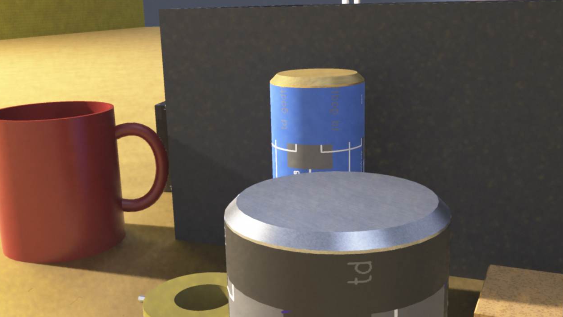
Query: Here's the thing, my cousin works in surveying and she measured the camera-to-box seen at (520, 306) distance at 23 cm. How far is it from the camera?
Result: 23 cm
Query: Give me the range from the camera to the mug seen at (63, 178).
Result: ~31.6 cm
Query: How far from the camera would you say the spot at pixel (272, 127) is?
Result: ~25.8 cm
